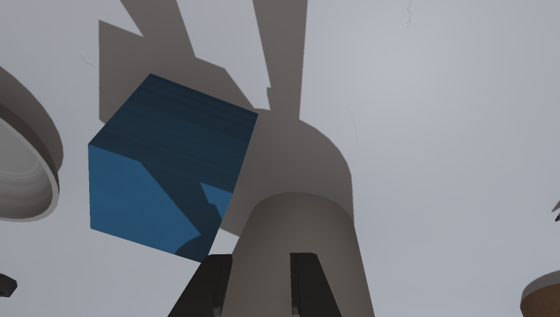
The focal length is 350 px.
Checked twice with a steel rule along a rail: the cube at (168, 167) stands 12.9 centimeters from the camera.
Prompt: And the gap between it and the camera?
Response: The camera is 12.9 centimeters from the cube at (168, 167).

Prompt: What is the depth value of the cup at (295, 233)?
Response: 17.5 centimeters.

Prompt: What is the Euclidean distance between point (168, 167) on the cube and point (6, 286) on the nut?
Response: It comes to 31.3 centimeters.

